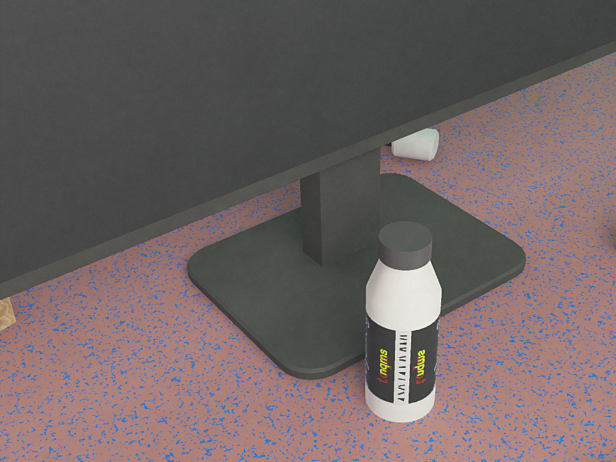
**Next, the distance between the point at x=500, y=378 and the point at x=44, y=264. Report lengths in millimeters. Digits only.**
296

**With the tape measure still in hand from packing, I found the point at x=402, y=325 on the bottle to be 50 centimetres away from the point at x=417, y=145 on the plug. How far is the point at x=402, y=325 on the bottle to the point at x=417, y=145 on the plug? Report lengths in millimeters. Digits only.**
500

